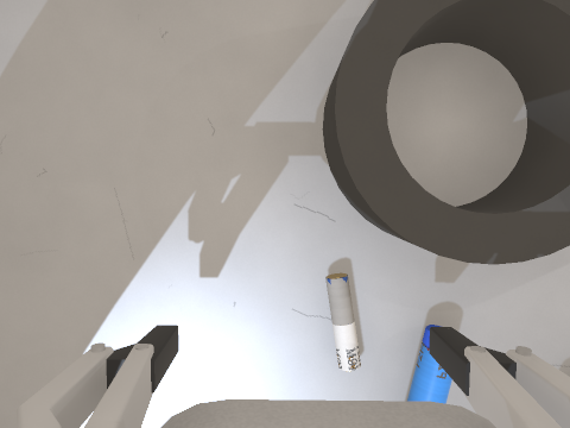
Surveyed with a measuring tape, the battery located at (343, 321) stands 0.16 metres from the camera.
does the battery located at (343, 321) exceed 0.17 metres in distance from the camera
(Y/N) N
